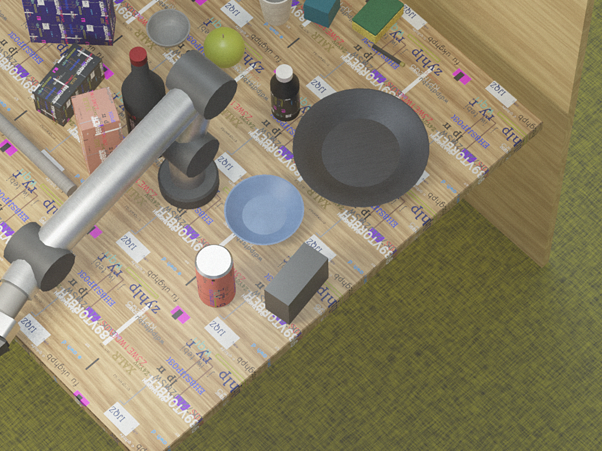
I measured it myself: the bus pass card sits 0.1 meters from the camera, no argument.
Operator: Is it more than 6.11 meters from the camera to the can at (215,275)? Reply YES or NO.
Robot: NO.
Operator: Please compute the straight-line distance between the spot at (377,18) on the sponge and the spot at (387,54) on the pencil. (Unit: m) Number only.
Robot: 0.07
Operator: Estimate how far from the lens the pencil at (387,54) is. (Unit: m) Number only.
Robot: 4.29
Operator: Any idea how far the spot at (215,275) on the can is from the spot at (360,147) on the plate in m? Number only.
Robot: 0.42
